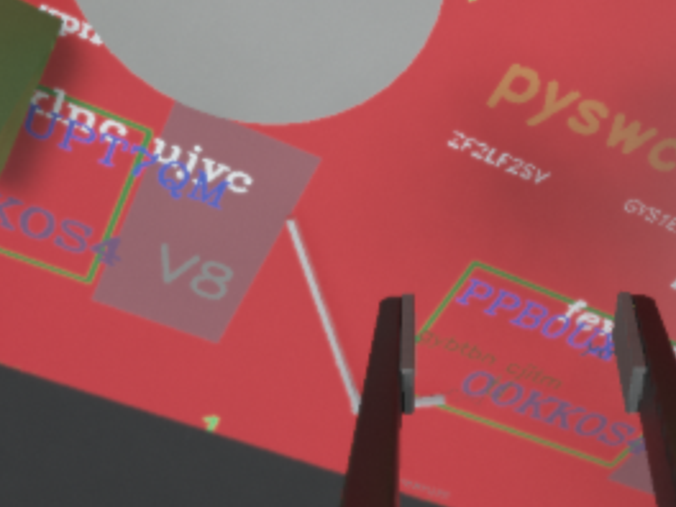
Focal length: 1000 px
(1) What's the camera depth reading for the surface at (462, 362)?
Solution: 31.4cm.
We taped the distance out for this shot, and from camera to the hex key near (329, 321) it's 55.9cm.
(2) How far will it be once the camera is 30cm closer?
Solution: That would be 25.9cm.
